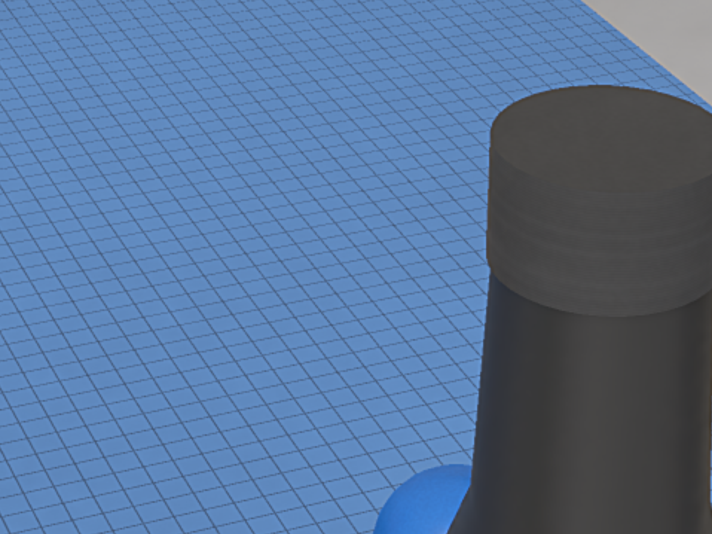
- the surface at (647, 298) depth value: 0.31m
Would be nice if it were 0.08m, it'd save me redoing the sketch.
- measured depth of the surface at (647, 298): 0.31m
